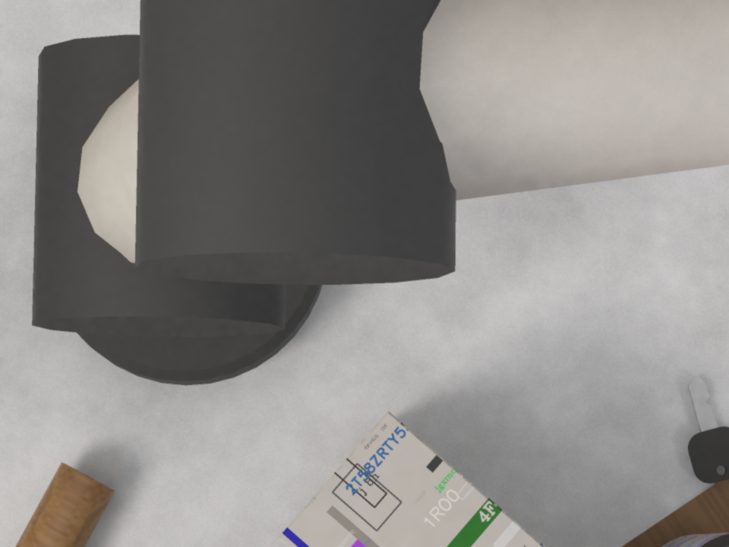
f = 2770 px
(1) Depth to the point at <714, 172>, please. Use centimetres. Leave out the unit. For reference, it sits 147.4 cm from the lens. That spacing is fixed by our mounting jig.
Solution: 147.4
